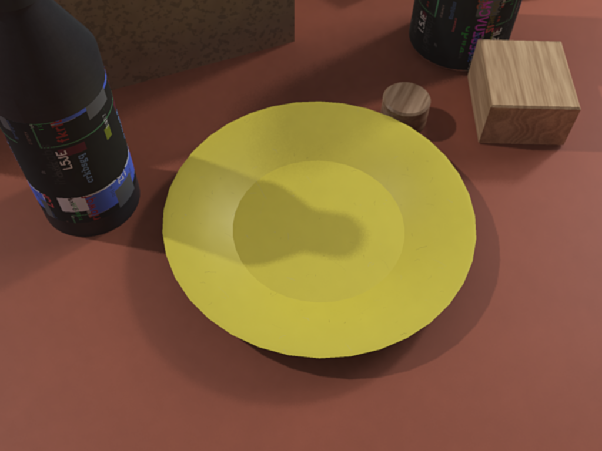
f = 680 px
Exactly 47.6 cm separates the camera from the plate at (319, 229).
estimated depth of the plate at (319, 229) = 47.6 cm.
